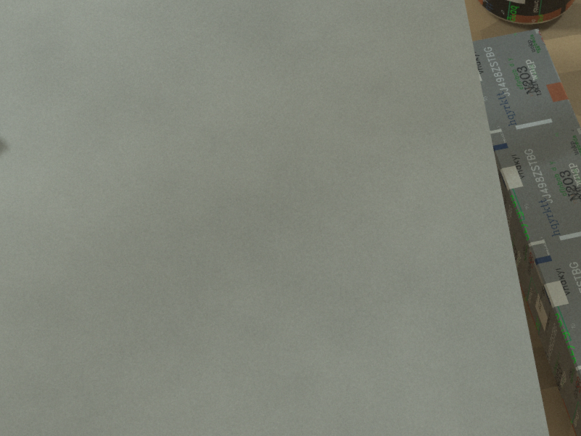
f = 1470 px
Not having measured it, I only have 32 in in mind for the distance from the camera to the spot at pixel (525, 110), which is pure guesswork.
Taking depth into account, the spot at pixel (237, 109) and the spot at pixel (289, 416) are 4.4 in apart.
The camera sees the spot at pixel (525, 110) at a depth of 25.6 in.
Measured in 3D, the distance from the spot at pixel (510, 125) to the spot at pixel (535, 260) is 2.8 in.
